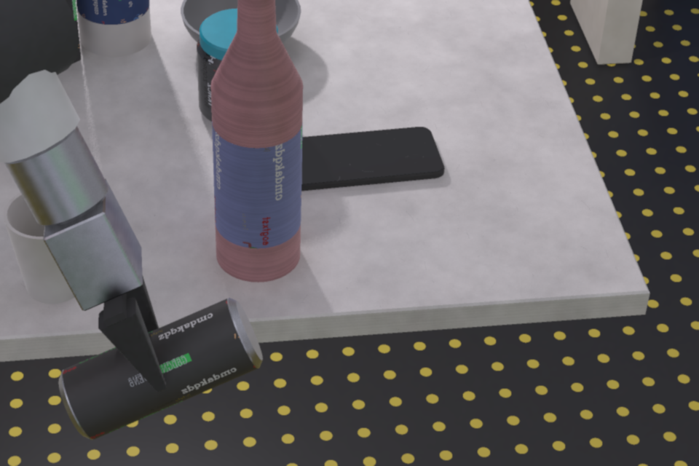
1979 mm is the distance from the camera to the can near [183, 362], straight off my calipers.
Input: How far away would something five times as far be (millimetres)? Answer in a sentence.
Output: Going by the figure you gave, it's 9895 mm.
